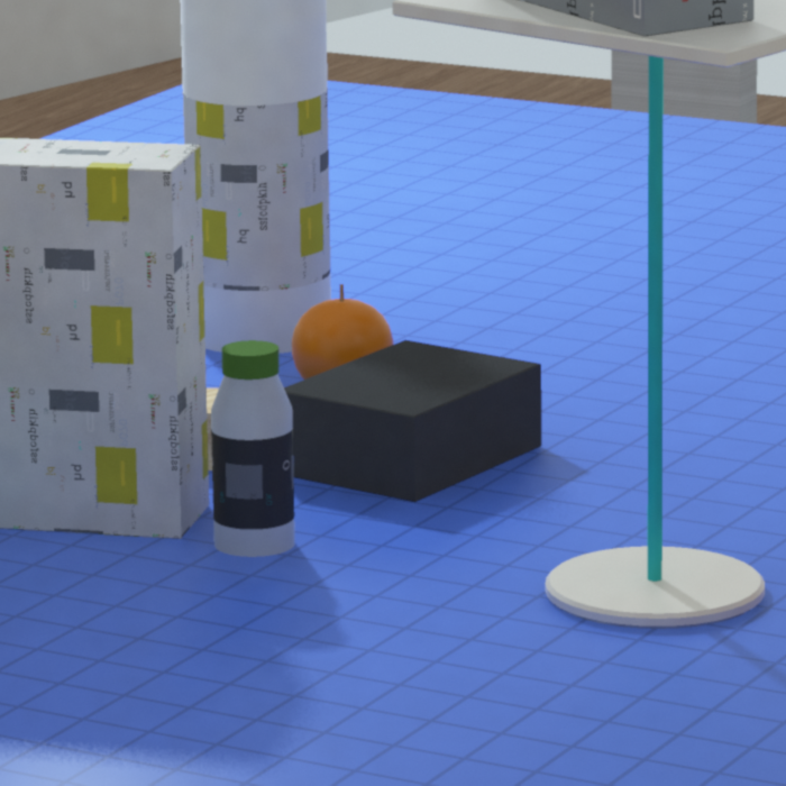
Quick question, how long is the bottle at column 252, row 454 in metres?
0.11
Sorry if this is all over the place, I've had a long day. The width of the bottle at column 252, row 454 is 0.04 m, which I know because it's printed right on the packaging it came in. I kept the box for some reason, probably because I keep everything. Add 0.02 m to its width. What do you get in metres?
0.06
